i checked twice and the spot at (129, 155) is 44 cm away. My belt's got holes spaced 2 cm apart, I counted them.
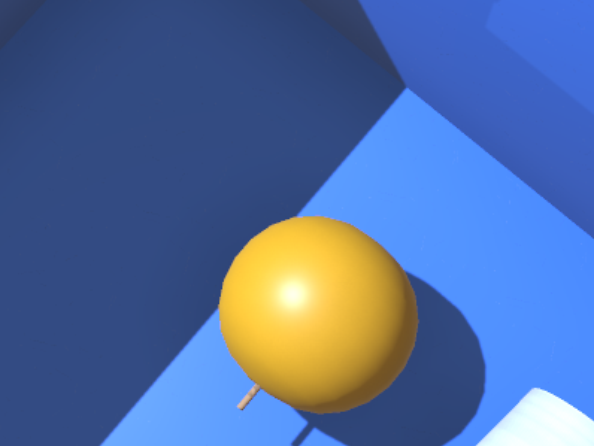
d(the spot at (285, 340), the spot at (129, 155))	9 cm
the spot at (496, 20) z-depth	35 cm
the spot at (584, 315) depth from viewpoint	43 cm
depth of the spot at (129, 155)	44 cm
